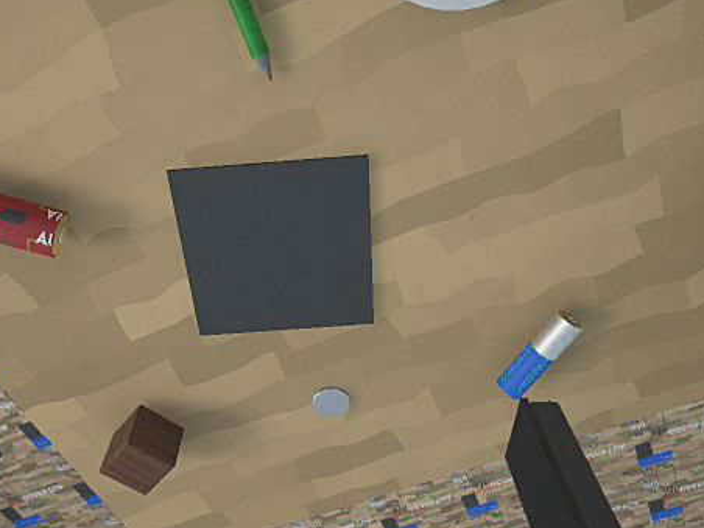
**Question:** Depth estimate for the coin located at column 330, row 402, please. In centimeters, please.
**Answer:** 32 centimetres

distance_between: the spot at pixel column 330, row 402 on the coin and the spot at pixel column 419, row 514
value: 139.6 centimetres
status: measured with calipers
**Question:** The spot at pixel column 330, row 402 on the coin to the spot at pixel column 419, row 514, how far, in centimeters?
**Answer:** 139.6 centimetres

